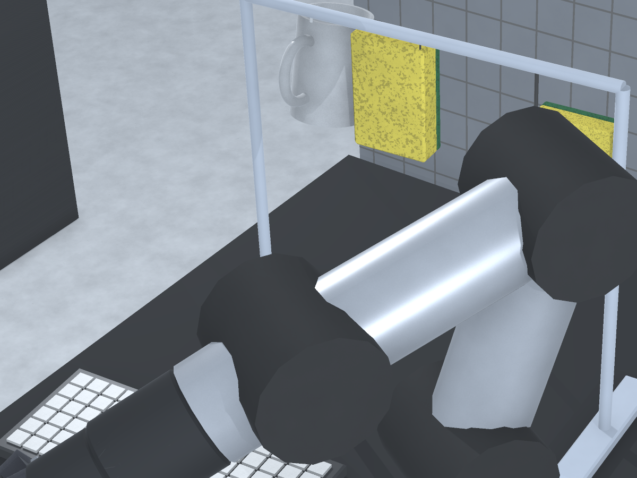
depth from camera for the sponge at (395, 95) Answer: 1525 mm
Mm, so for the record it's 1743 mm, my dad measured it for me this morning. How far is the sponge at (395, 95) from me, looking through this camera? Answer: 1743 mm
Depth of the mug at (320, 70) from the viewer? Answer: 1772 mm
